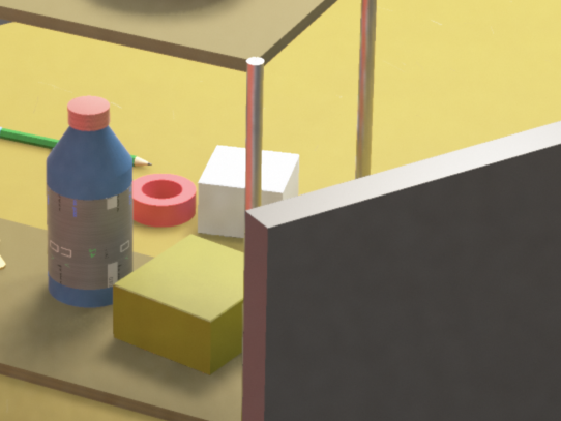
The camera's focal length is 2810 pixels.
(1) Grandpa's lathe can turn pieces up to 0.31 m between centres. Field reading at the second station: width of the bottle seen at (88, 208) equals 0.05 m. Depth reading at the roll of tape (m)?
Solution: 1.78
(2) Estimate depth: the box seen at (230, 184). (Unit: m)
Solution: 1.76
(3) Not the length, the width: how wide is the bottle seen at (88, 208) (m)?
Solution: 0.05
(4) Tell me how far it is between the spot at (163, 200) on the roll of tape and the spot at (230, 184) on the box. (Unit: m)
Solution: 0.05
